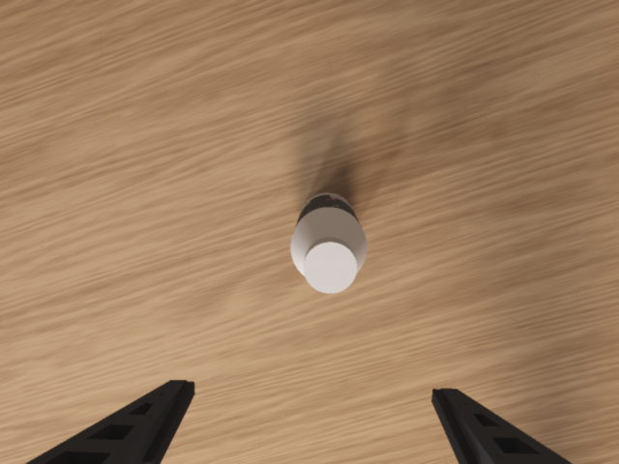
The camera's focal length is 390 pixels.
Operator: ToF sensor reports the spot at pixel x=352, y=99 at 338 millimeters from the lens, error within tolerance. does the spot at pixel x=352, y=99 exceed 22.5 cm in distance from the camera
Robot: yes
